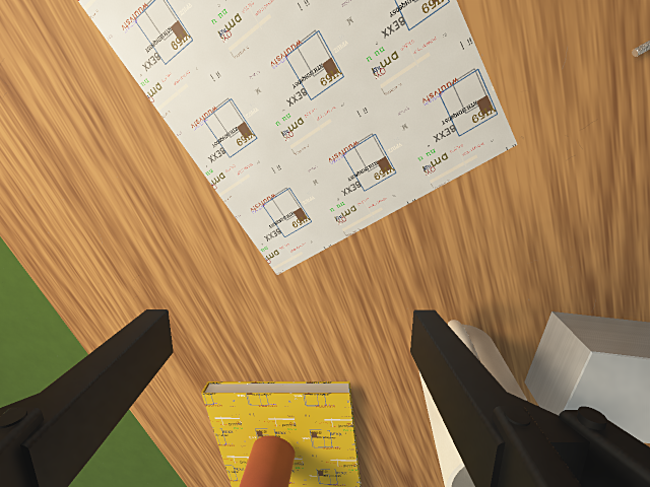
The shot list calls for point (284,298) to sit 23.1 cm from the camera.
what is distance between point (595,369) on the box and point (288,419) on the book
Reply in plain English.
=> 26.3 cm
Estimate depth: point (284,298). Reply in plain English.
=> Estimated at 28.9 cm.
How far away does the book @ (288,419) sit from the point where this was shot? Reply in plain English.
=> 32.3 cm from the camera.
